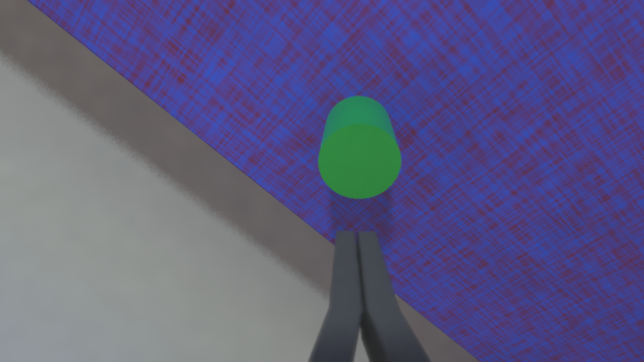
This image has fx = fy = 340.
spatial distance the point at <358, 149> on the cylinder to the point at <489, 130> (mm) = 85
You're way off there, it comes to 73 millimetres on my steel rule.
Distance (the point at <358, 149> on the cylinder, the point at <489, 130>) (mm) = 73
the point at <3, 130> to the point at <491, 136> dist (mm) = 309
